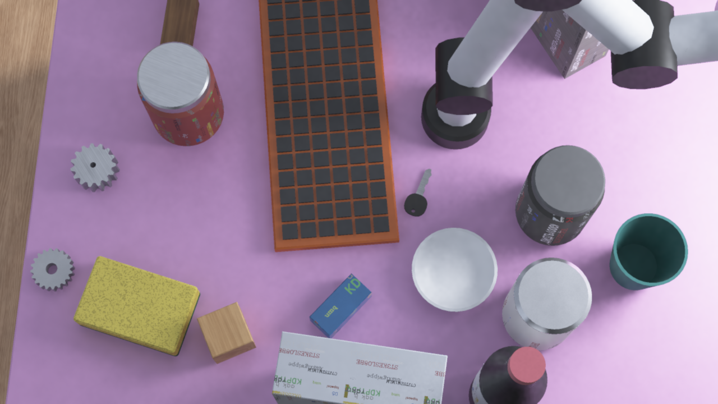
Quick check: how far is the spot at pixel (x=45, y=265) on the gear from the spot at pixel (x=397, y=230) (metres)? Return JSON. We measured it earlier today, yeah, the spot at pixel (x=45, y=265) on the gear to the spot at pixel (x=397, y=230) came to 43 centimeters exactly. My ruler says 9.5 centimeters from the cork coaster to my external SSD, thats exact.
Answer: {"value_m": 0.43}
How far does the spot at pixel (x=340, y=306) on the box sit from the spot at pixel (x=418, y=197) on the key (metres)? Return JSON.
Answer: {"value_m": 0.17}
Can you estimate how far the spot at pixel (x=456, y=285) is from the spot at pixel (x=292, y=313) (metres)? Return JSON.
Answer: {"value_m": 0.2}
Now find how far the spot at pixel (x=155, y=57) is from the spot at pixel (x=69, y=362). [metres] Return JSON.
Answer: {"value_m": 0.38}
